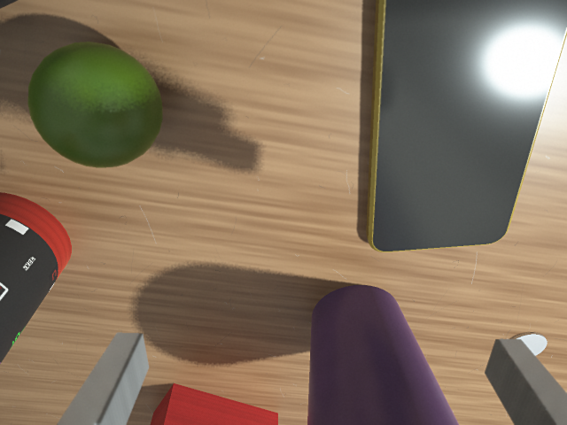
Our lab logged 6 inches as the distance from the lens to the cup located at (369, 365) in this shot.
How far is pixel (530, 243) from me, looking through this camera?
~7.2 inches
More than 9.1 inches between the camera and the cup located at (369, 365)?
no
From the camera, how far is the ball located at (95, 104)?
~4.2 inches
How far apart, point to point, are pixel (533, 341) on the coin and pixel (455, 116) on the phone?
~6.2 inches
